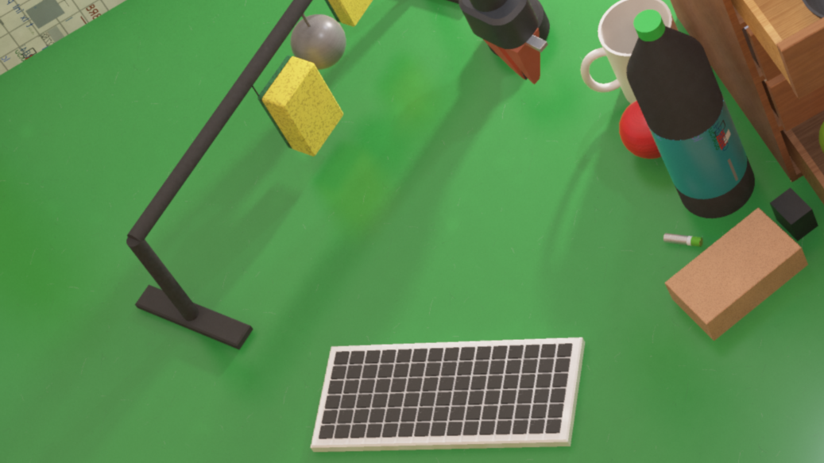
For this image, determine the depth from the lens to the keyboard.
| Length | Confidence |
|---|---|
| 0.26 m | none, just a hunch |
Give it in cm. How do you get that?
Real size ≈ 30.0 cm
Edges: (321, 397), (577, 391)
Size in pixels = √((577 − 321)² + (397 − 391)²) = 256 px
Focal length ≈ 2530 px
Distance = focal length × real size ÷ size in pixels = 2530 × 30.0 ÷ 256 = 296.5 cm
